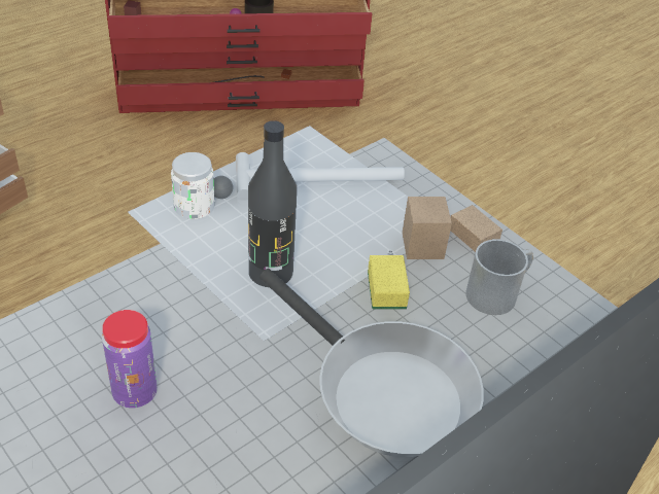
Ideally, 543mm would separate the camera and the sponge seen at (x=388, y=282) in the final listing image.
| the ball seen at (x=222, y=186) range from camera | 1580mm. |
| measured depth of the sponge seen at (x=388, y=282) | 1424mm. |
